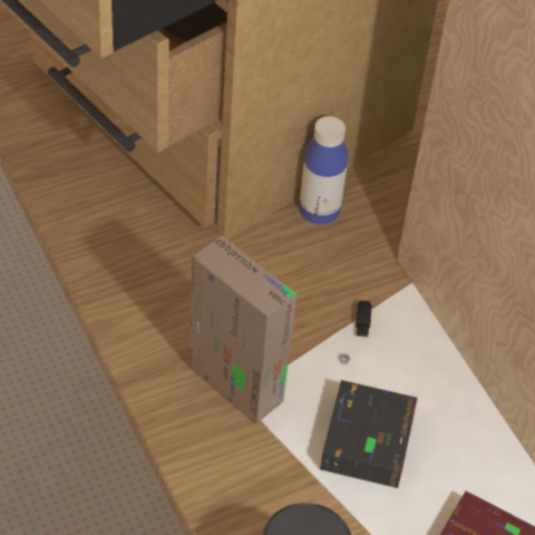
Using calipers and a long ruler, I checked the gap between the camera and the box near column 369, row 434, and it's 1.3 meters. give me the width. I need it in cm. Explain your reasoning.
Distance from the camera = 130.0 cm, as given
Edge pixels: (330, 424), (407, 442)
Apparent size = sqrt((407 - 330)^2 + (442 - 424)^2) = 79 px
Focal length ≈ 1430 px
Actual size = distance from the camera * apparent size / focal length = 130.0 * 79 / 1430 = 7.2 cm
